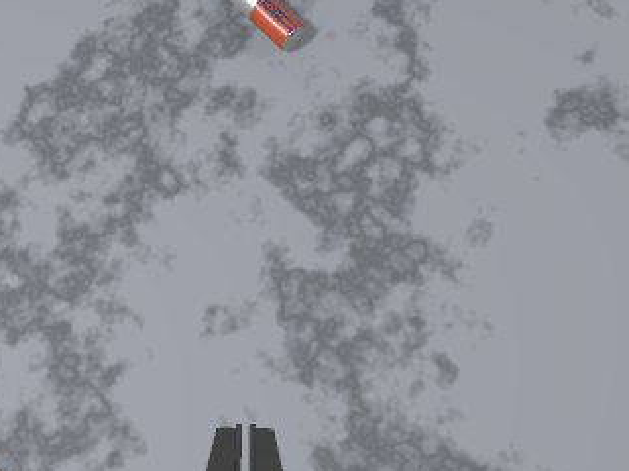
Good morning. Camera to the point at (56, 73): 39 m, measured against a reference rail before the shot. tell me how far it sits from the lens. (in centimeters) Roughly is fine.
I think there's been a mix-up: it looks like 39 cm, not 39 m.
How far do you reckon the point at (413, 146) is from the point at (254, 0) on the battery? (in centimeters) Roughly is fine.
~9 cm.
